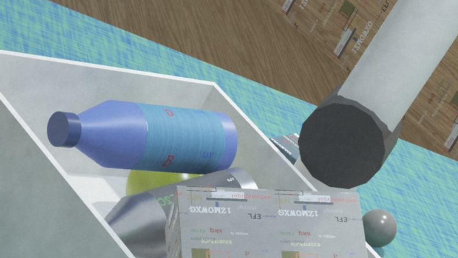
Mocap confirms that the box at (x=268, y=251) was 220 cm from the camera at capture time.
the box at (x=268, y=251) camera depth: 220 cm.
